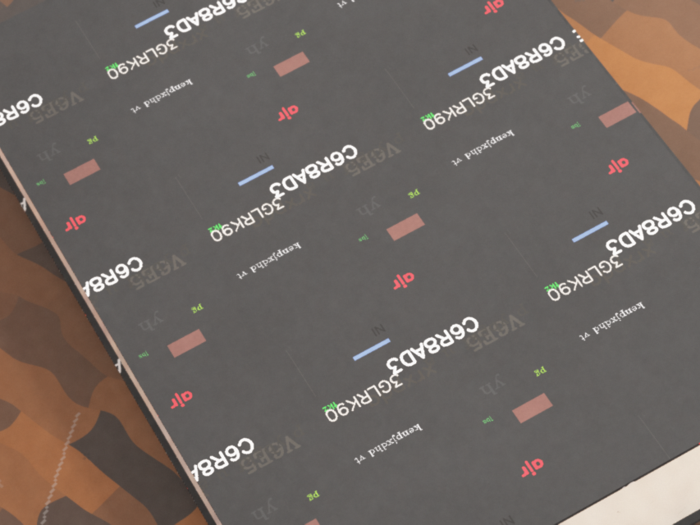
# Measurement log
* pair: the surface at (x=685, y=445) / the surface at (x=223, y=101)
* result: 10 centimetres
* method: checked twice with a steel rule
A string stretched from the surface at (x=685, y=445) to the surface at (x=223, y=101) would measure 10 centimetres.
